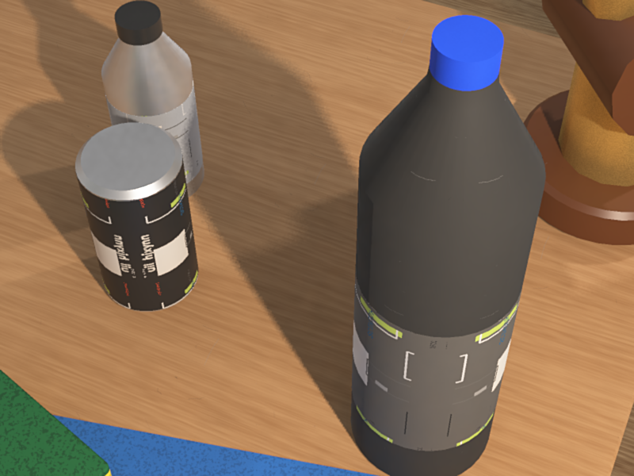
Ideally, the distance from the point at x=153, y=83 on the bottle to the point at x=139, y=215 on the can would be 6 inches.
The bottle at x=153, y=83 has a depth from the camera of 29.4 inches.
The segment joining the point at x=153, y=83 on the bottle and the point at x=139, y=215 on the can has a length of 4.1 inches.
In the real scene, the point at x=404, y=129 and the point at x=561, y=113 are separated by 14.5 inches, point to point.
